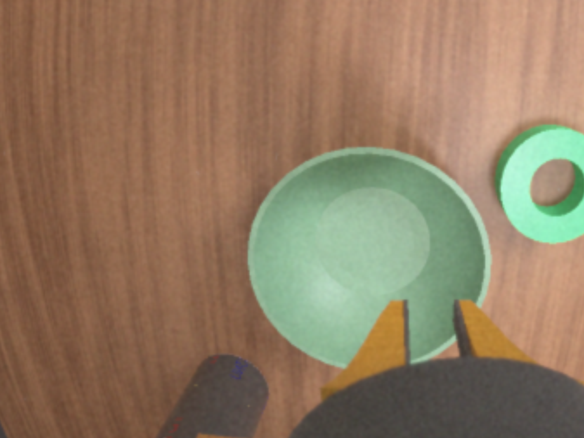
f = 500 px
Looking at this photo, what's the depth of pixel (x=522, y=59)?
23 centimetres
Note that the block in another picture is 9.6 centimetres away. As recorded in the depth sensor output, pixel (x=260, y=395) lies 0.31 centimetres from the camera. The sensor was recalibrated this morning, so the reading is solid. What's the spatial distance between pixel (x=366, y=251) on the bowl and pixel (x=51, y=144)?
22 centimetres
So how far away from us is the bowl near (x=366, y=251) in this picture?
27.7 centimetres
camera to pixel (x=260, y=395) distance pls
It looks closer to 30.6 centimetres, so I'd double-check that 0.31 centimetres.
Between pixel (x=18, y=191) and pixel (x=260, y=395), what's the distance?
22.3 centimetres
